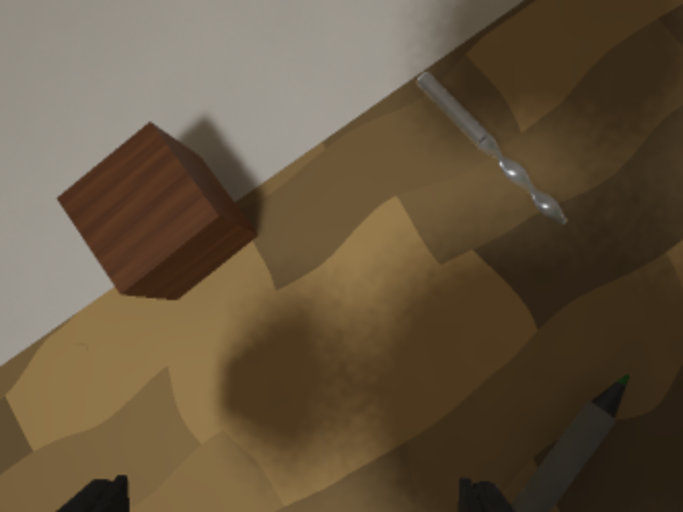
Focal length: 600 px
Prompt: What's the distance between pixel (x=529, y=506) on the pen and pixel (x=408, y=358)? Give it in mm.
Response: Approx. 49 mm.

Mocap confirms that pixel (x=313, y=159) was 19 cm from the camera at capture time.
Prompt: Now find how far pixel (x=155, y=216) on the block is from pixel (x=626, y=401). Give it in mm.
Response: Approx. 139 mm.

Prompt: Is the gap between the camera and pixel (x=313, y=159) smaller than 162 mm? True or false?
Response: False.

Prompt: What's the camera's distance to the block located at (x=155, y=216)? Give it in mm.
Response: Approx. 160 mm.

